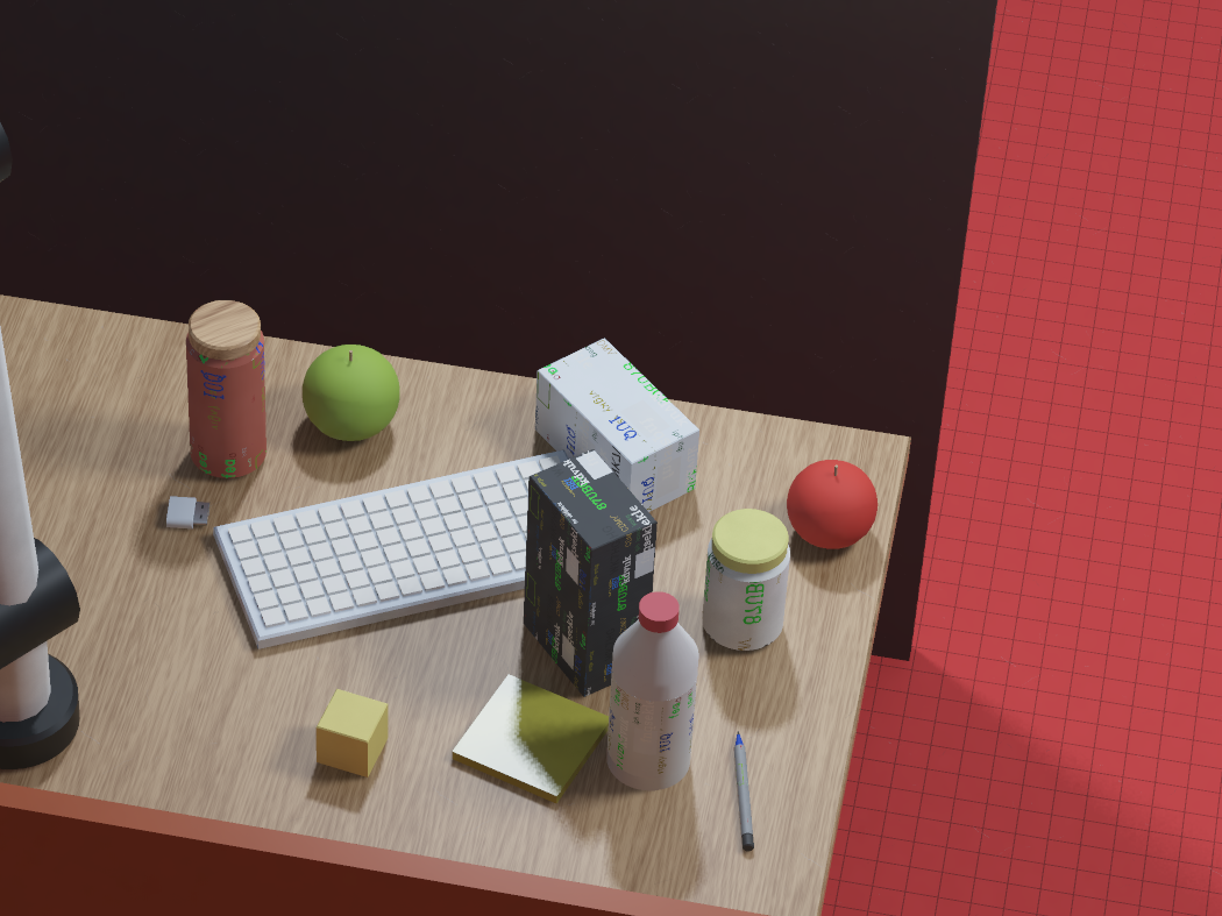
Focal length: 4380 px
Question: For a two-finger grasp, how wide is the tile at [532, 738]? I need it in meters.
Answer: 0.09m.

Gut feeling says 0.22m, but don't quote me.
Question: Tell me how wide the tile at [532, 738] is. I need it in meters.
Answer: 0.09m.

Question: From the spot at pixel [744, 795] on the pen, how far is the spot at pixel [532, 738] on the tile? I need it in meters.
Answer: 0.17m.

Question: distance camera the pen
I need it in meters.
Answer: 3.37m.

